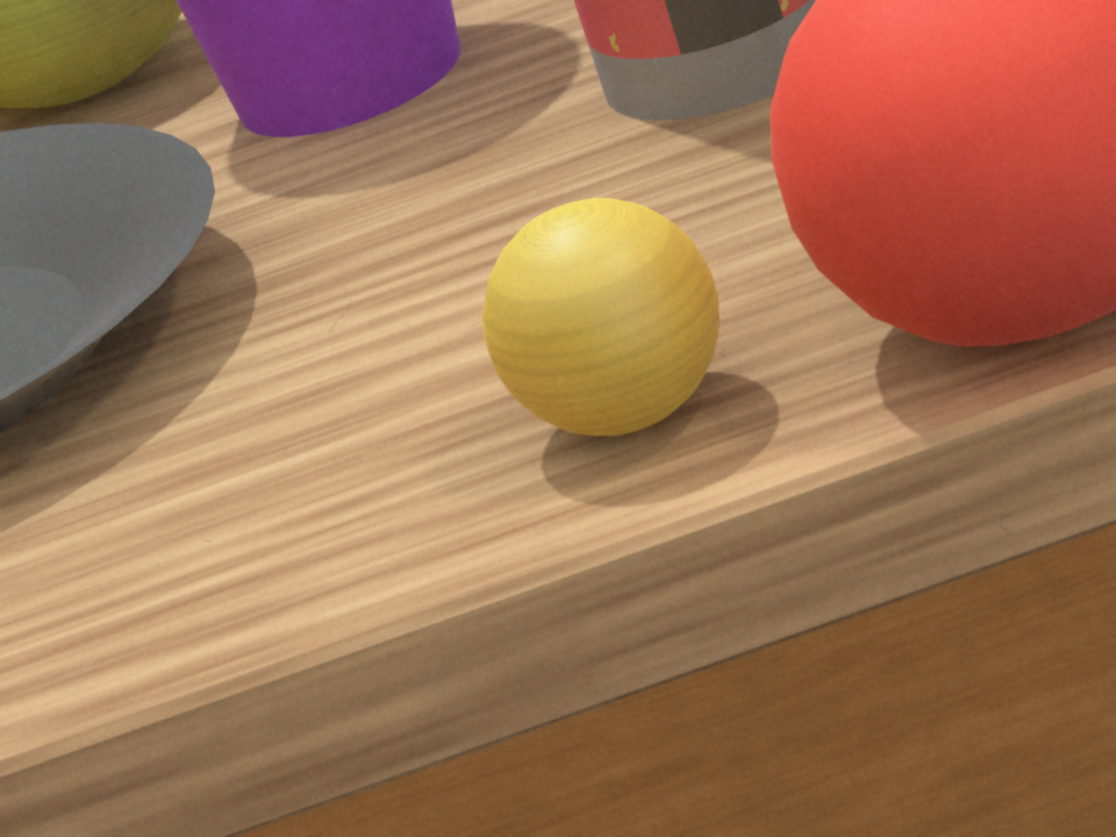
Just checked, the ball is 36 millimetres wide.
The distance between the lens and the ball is 511 millimetres.
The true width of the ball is 36 millimetres.
